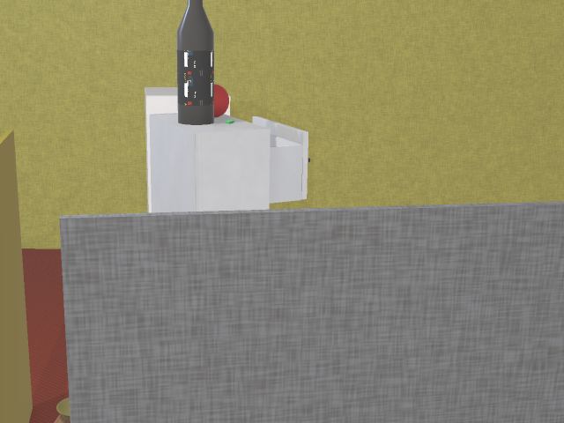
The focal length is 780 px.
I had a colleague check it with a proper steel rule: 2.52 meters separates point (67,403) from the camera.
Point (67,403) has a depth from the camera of 2.52 meters.
